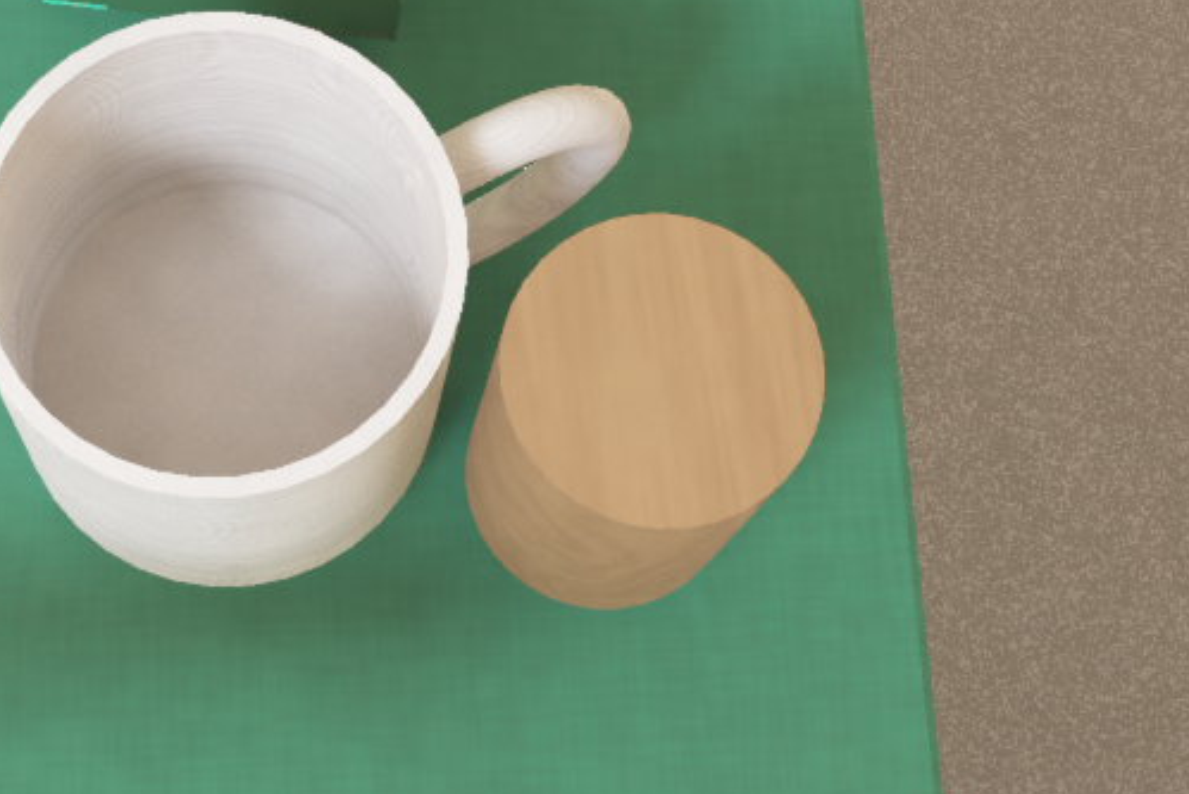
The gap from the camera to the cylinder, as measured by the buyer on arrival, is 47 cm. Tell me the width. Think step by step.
Distance = 47.0 cm (from the question)
Opposite edges: (514, 296), (749, 516)
Size in pixels = sqrt((749 - 514)^2 + (516 - 296)^2) = 322 px
Focal length ≈ 2490 px
True size = distance * size in pixels / focal length = 47.0 * 322 / 2490 = 6.1 cm
